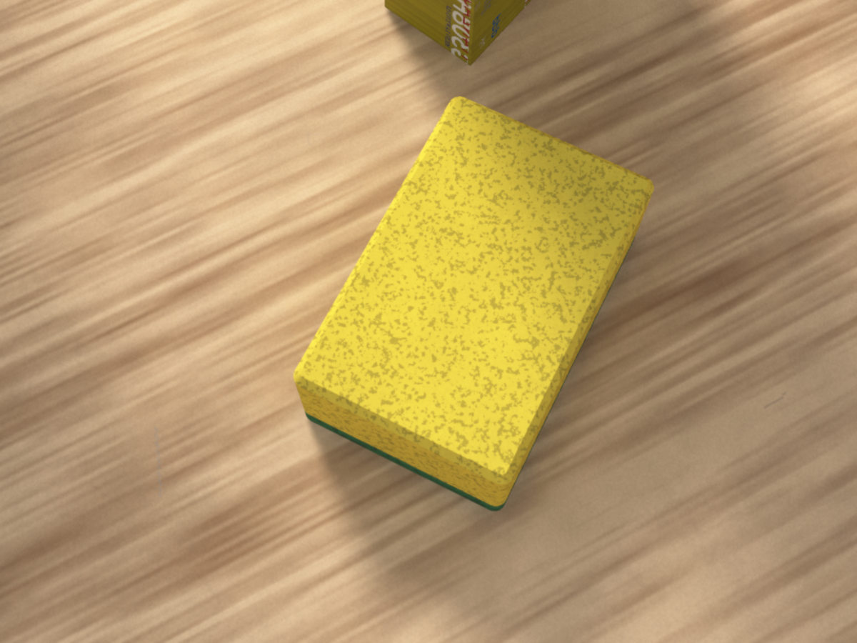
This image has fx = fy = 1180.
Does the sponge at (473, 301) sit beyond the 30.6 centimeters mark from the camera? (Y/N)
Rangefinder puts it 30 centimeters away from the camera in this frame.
N
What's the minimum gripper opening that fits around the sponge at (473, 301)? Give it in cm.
6.1 centimeters
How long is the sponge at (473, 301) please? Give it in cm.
9.7 centimeters
